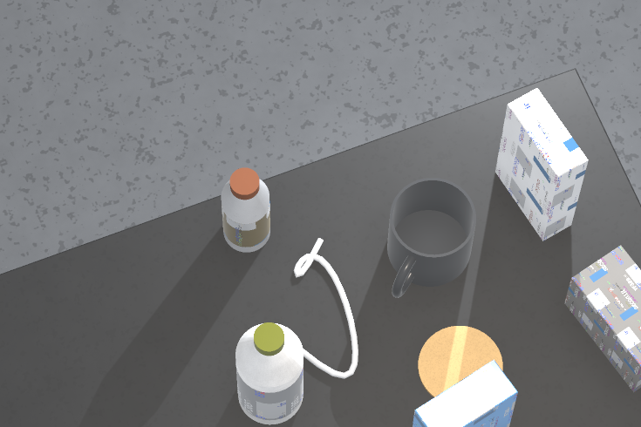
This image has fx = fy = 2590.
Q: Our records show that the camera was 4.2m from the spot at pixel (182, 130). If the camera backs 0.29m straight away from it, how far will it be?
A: 4.49m
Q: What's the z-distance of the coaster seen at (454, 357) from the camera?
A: 3.1m
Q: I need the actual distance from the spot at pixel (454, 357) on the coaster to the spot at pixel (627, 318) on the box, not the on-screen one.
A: 0.22m
